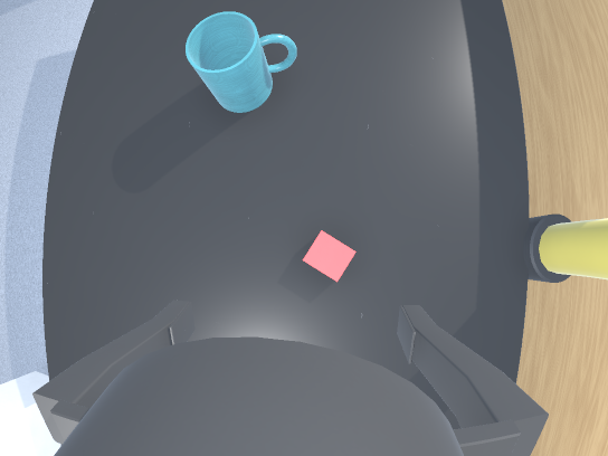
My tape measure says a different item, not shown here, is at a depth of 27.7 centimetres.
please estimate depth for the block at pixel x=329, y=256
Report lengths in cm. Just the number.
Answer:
38.3
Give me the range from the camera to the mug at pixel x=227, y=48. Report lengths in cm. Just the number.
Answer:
39
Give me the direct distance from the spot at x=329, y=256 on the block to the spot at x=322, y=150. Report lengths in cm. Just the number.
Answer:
12.9
